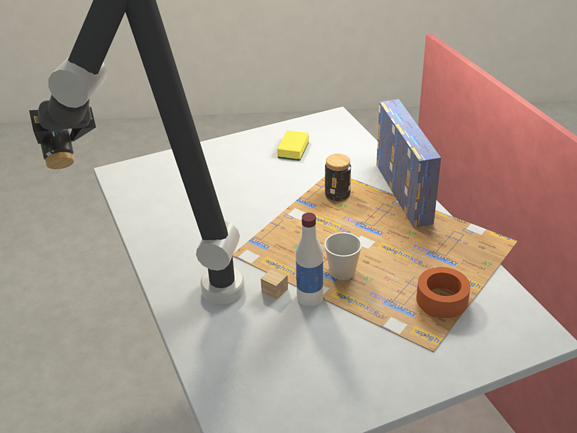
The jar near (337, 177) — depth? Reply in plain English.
Relative to the camera, the jar near (337, 177) sits at a depth of 6.5 ft.
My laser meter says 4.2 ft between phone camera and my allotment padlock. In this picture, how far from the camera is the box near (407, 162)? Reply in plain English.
The box near (407, 162) sits 6.2 ft from the camera.
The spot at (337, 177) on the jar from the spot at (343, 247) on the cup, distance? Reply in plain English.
The vector from the spot at (337, 177) on the jar to the spot at (343, 247) on the cup has a length of 0.8 ft.
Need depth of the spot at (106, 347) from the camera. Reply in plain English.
The distance between the lens and the spot at (106, 347) is 9.6 ft.
